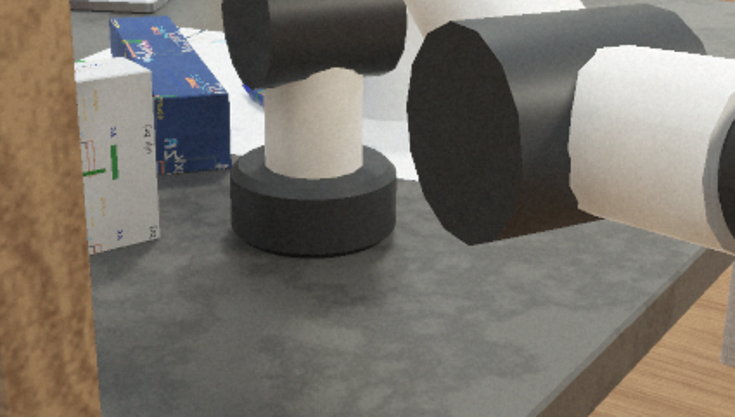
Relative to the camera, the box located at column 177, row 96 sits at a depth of 65.5 cm.
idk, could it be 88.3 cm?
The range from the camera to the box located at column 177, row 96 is 65.5 cm.
